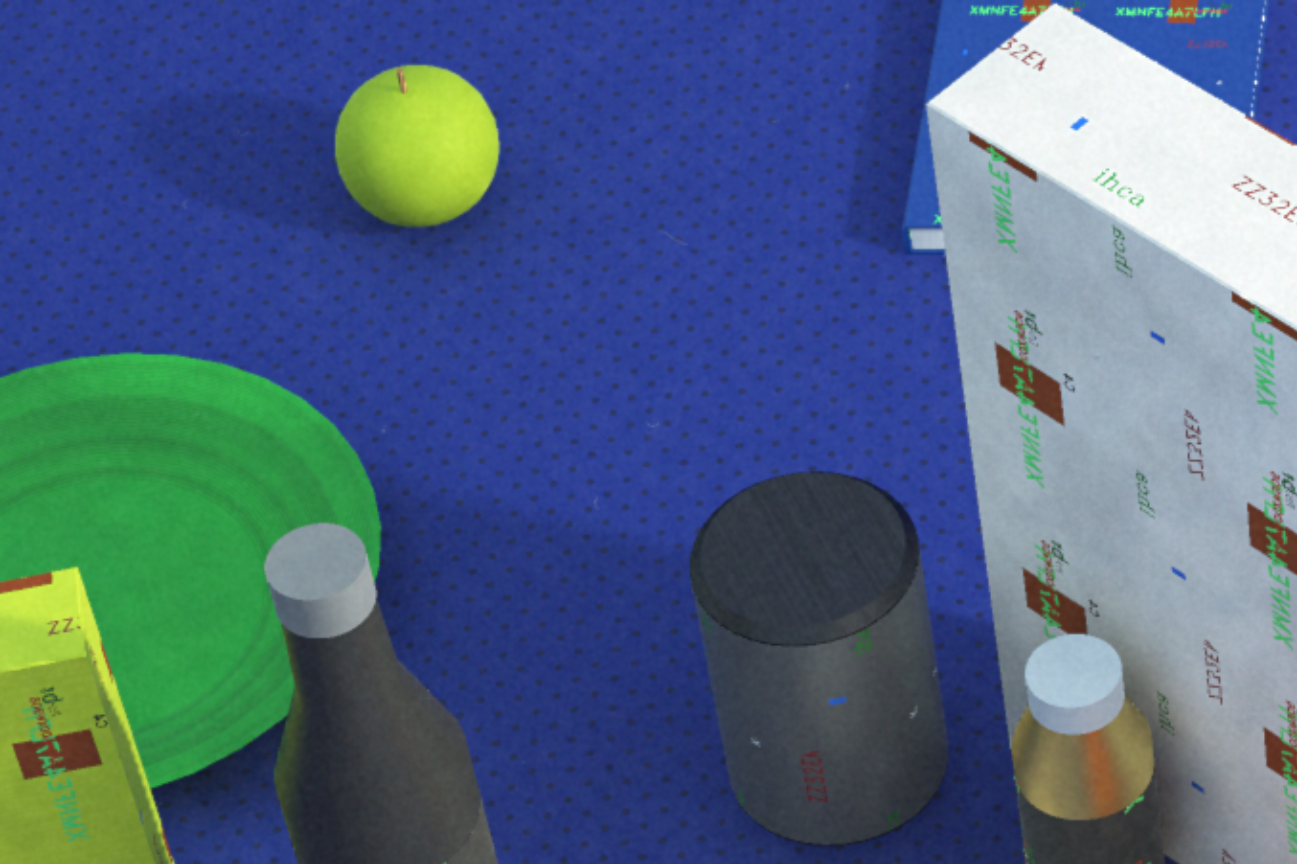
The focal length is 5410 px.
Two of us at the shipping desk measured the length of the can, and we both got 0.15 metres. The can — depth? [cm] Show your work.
Real size = 15.0 cm (from the question)
Edges: (790, 474), (852, 844)
Size in the image = √((852 − 790)² + (844 − 474)²) = 375 px
Depth = focal length × real size ÷ size in the image = 5410 × 15.0 ÷ 375 = 216.4 cm
